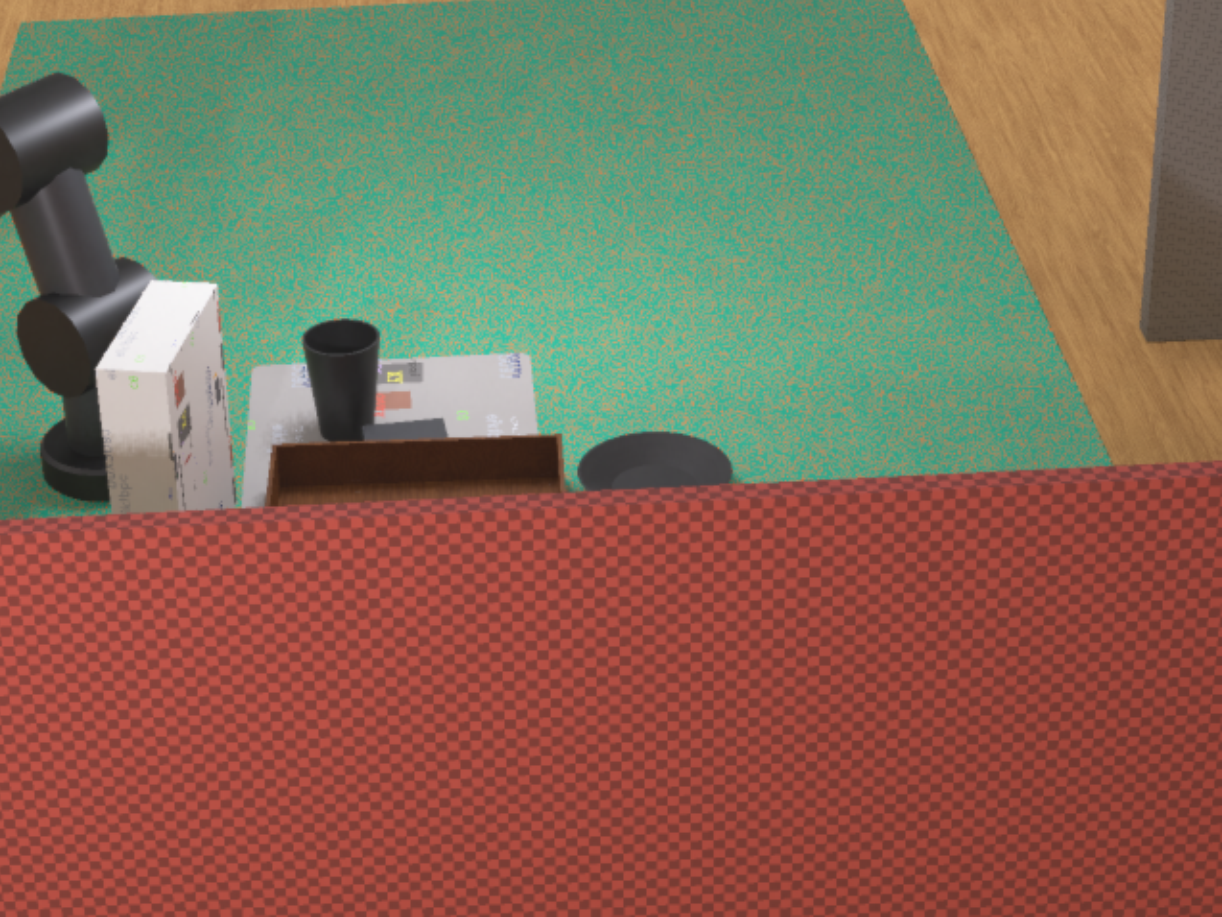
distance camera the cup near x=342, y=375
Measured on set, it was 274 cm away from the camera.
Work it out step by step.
Distance from the camera = 274.0 cm (your figure)
So the depth is 274.0 cm.
